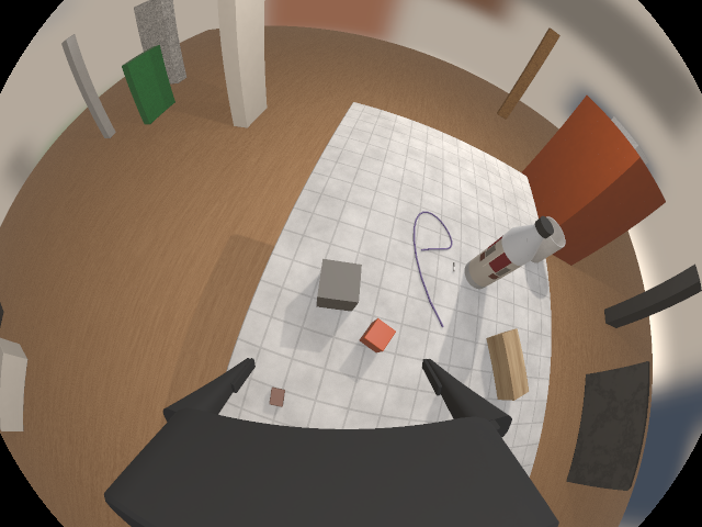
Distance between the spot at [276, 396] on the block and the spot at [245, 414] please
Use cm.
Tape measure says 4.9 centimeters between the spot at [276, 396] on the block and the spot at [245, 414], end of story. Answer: 4.9 centimeters
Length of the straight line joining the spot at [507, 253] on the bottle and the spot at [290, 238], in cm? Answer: 28.4 centimeters
